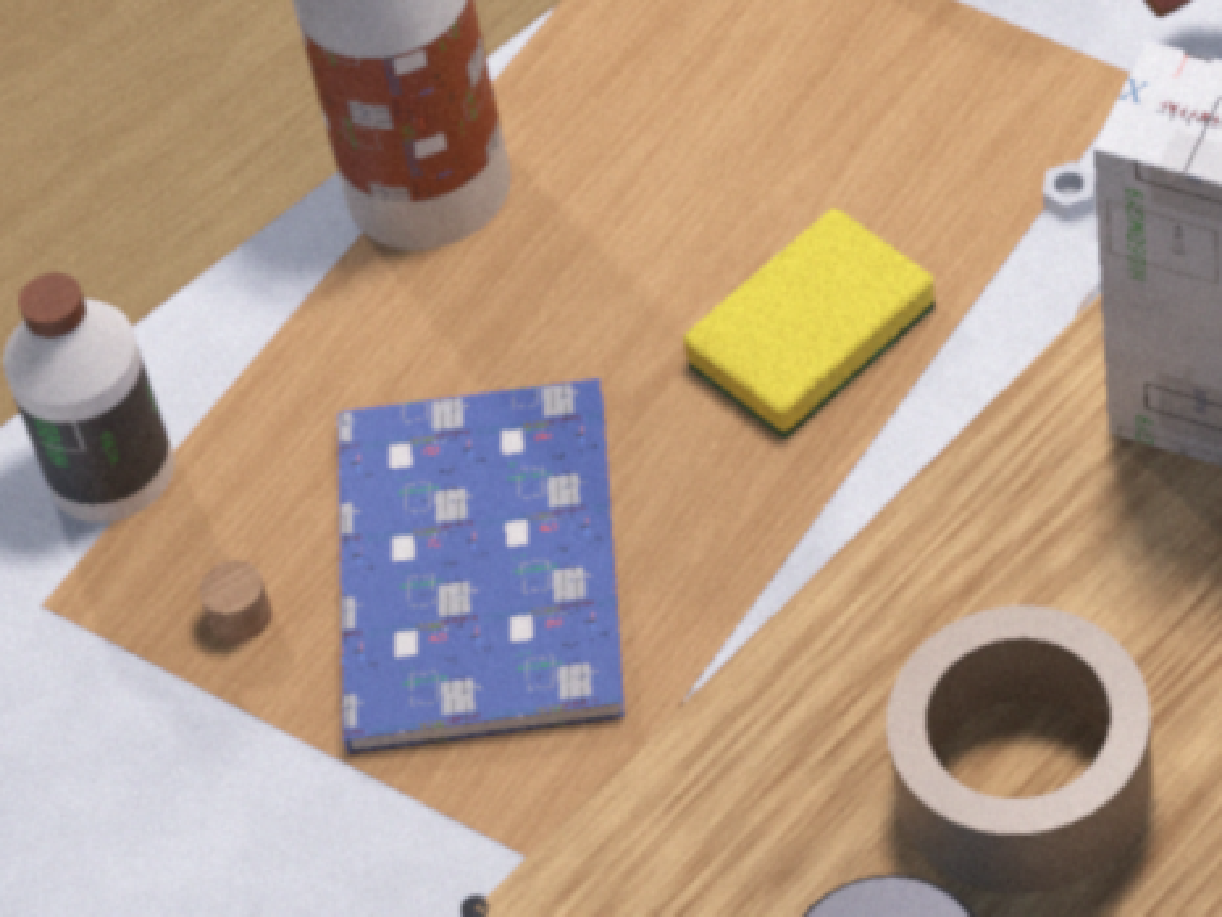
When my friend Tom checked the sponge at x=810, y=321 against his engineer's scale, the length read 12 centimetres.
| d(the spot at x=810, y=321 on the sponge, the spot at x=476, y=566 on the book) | 21 centimetres. |
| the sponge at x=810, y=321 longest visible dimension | 12 centimetres. |
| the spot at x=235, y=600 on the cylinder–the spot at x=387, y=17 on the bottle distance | 30 centimetres. |
